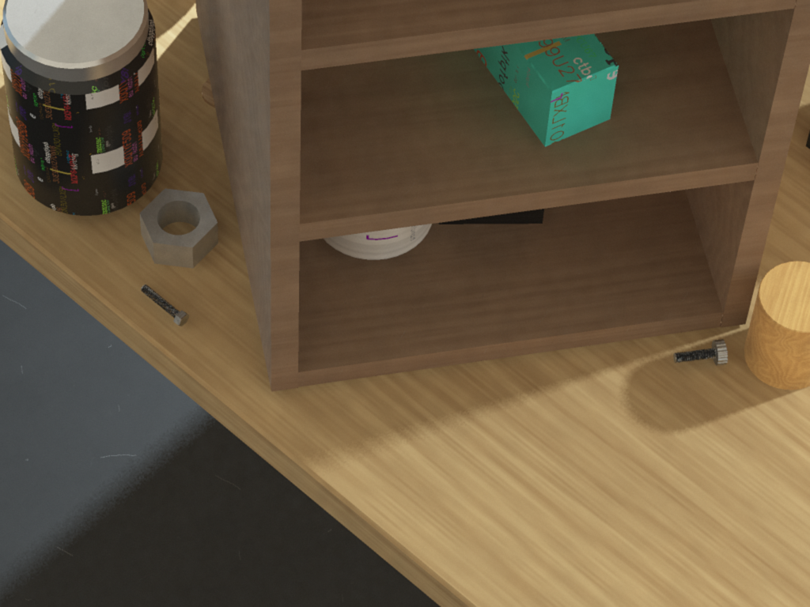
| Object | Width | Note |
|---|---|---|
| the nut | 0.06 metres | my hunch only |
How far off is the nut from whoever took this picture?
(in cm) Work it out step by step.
Real span ≈ 4.3 cm
Edges: (141, 228), (217, 228)
Span in pixels = 217 − 141 = 76 px
Focal length ≈ 2760 px
Depth = focal length × real span ÷ span in pixels = 2760 × 4.3 ÷ 76 = 156.2 cm
